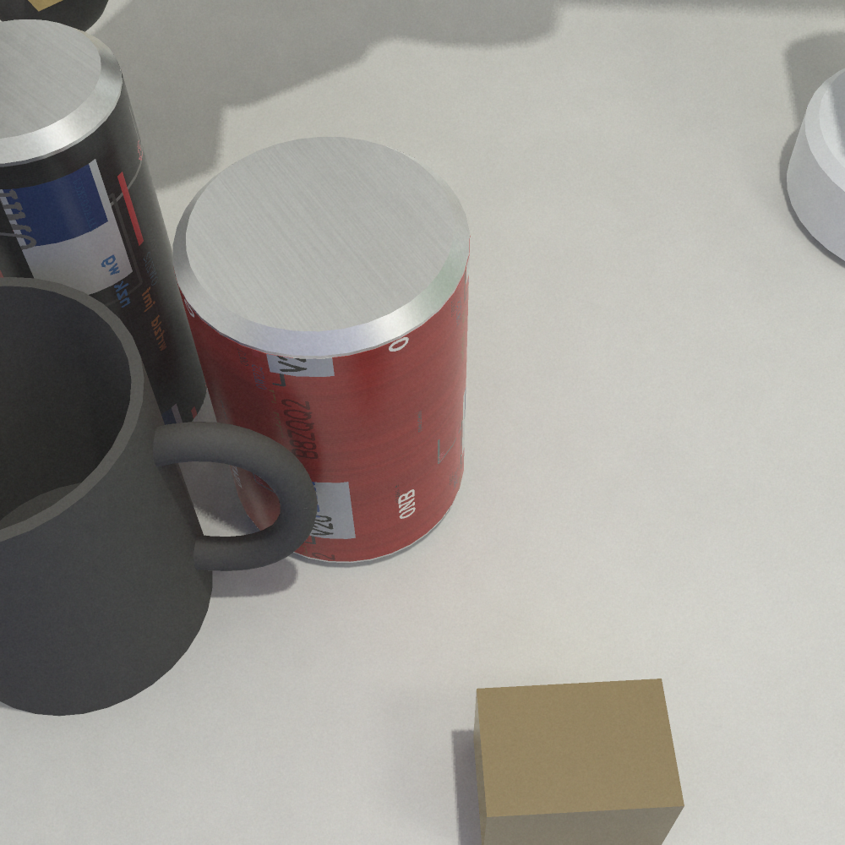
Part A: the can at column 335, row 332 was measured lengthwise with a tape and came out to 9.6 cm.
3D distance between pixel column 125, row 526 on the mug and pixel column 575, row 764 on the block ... 9.5 cm.
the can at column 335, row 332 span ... 9.6 cm.
